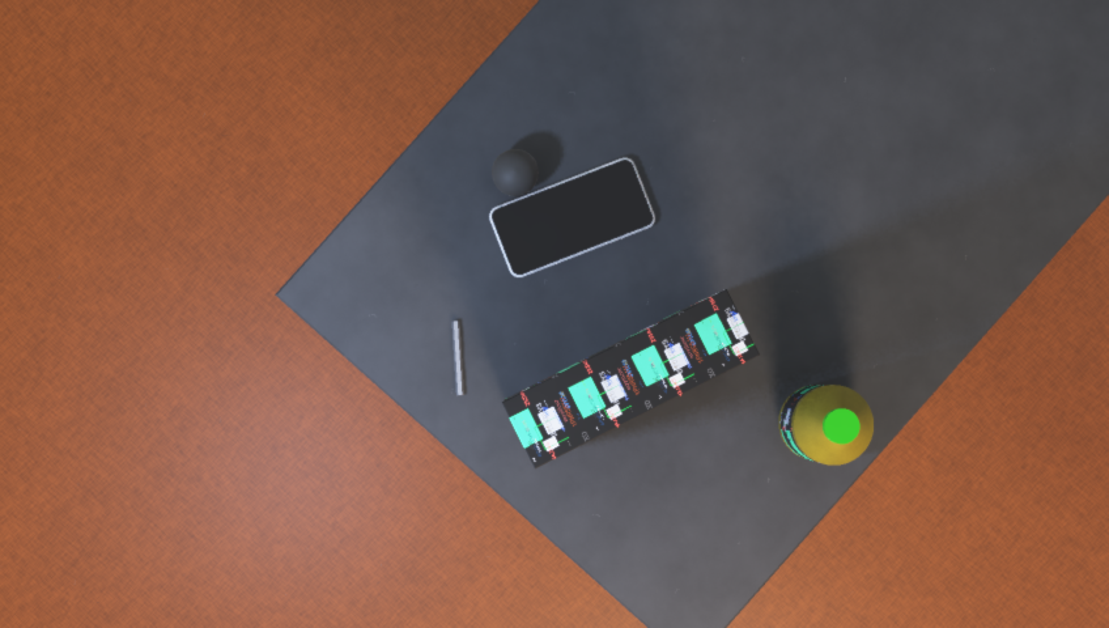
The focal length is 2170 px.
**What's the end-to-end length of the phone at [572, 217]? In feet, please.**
0.5 feet

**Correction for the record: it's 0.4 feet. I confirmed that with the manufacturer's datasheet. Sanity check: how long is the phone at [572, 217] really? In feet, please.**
0.4 feet

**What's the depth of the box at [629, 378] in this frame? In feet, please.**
4.9 feet

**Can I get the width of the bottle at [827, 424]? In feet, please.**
0.2 feet

